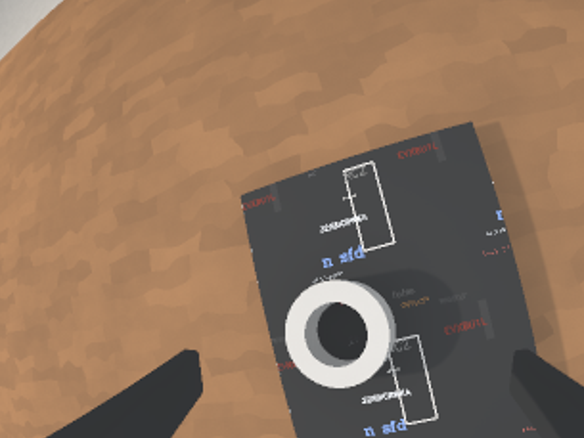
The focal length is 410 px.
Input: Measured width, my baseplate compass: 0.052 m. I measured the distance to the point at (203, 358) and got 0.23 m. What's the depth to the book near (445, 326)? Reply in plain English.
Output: The distance from the camera to the book near (445, 326) is 0.173 m.
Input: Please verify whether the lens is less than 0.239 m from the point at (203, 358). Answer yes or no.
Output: yes
